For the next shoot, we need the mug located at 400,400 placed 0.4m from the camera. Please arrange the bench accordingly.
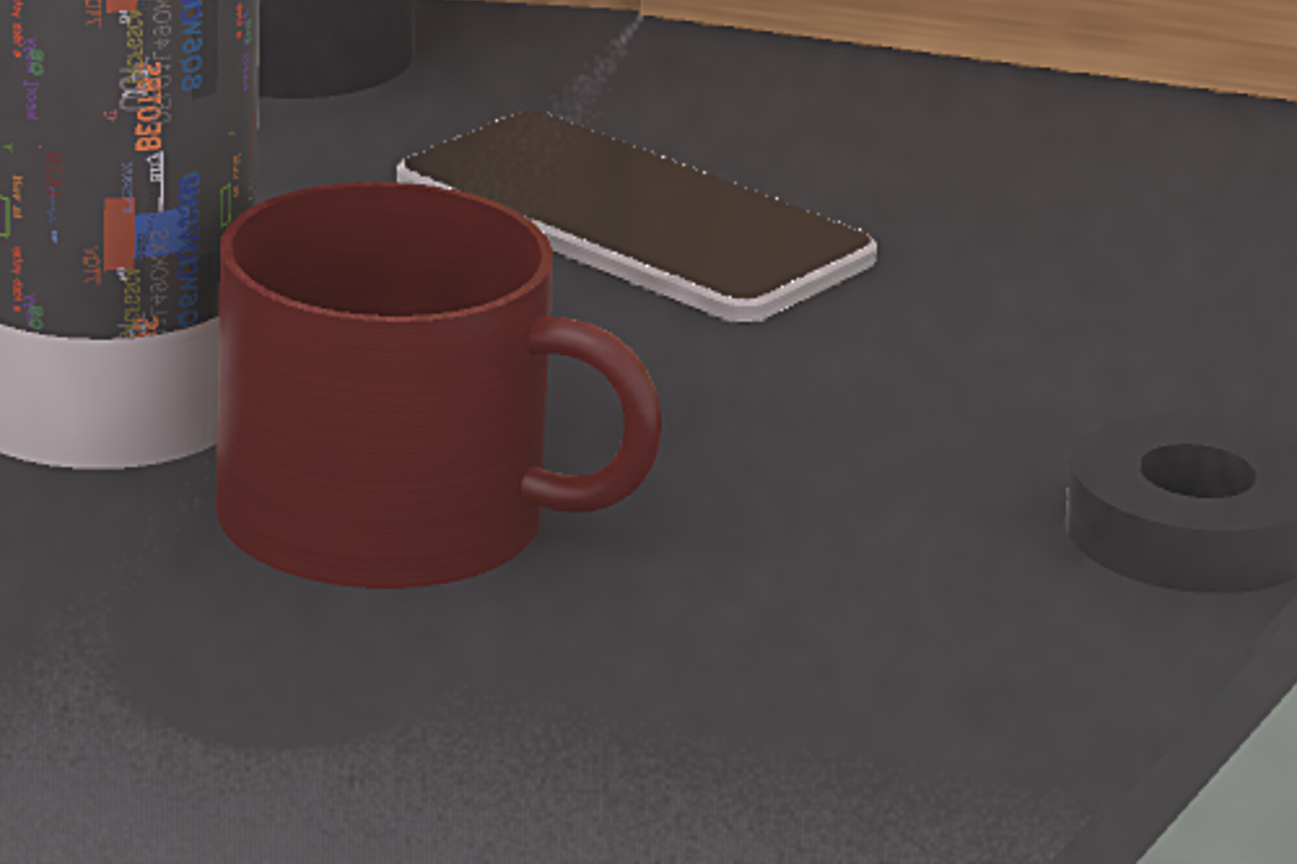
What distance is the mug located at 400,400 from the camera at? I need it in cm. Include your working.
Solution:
True size ≈ 11.6 cm
Endpoints: (219, 385), (652, 385)
Size in the image = 652 - 219 = 433 px
Focal length ≈ 4600 px
Depth = focal length × true size / size in the image = 4600 × 11.6 / 433 = 123.2 cm
